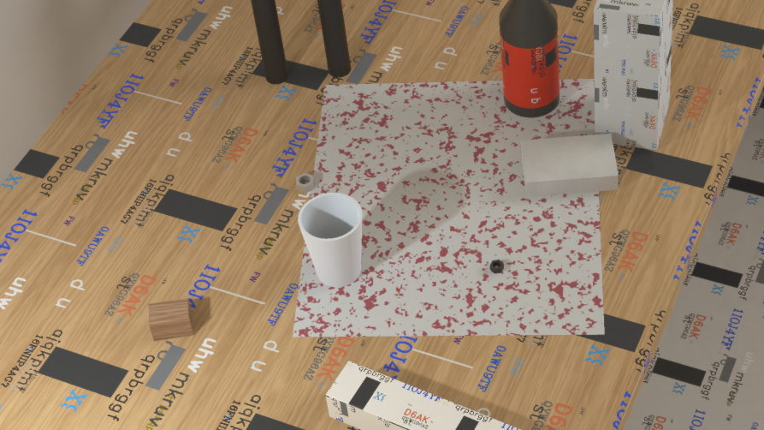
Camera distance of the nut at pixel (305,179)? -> 6.1 ft.
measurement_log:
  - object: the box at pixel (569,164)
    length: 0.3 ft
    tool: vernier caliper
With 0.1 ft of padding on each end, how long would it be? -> 0.5 ft.
